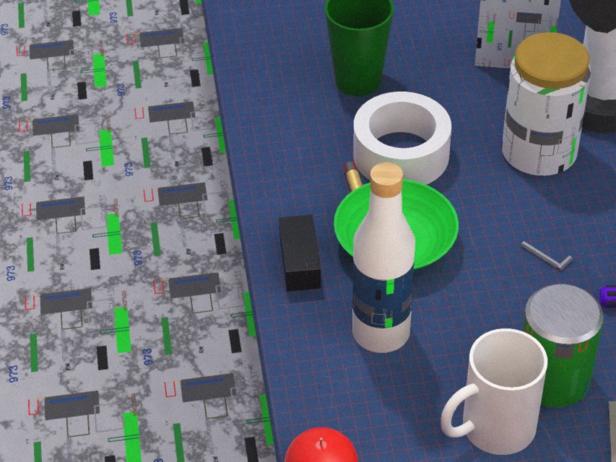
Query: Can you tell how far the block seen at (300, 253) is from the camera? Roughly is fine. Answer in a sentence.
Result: The camera is 1.6 meters from the block seen at (300, 253).
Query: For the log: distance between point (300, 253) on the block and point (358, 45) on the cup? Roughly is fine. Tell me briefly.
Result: About 0.3 meters apart.
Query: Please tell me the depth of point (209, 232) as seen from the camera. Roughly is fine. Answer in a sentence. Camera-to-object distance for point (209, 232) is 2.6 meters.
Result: No need to estimate: it's 2.6 meters.
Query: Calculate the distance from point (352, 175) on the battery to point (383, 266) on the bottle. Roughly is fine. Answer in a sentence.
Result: I get 0.3 meters.
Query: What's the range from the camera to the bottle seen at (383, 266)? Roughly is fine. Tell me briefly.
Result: 1.5 meters from the camera.
